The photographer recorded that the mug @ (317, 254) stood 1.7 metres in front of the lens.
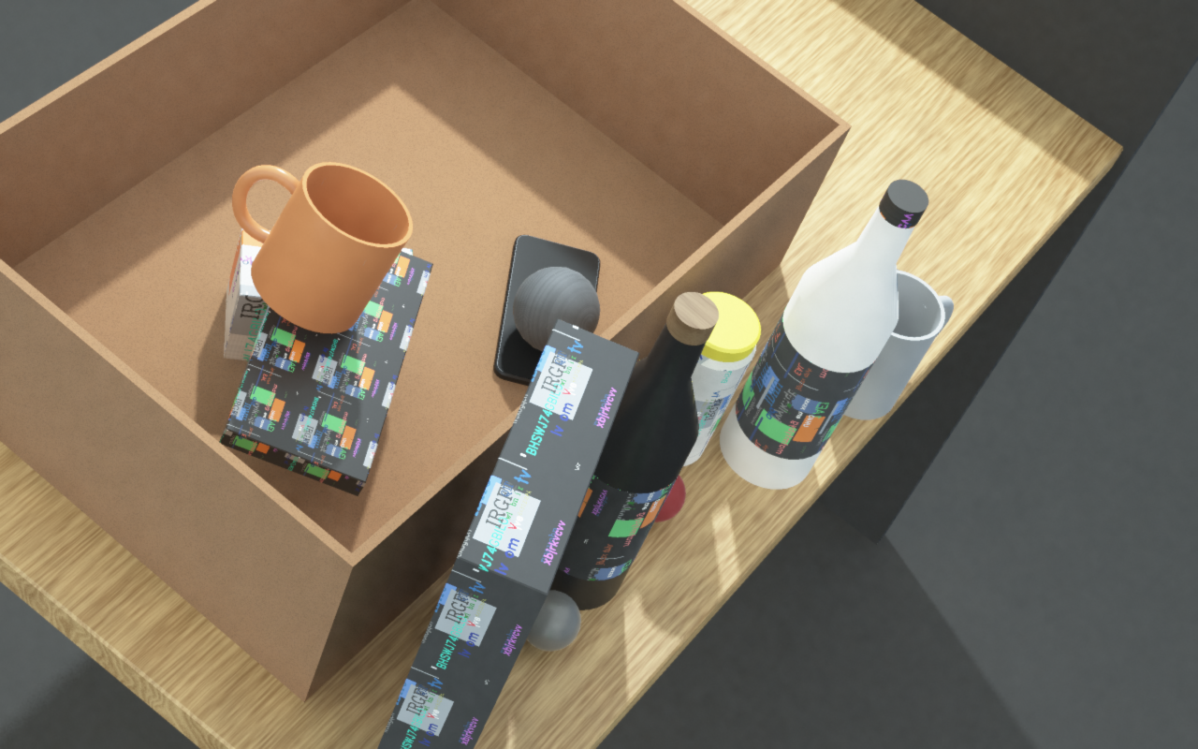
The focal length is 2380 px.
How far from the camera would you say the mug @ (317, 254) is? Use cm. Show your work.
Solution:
Depth: about 170.0 cm (given)
There's nothing to calculate: the depth is 170.0 cm.
